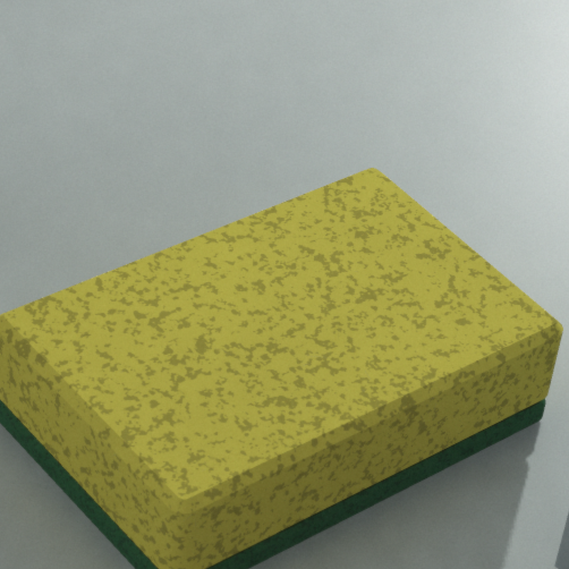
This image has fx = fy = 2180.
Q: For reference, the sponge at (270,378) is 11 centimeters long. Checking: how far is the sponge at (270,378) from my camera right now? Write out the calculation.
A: Actual size = 11.0 cm, as given
Edge pixels: (52, 478), (483, 259)
Size in the image = sqrt((483 - 52)^2 + (478 - 259)^2) = 483 px
Distance from the camera = focal length * actual size / size in the image = 2180 * 11.0 / 483 = 49.6 cm
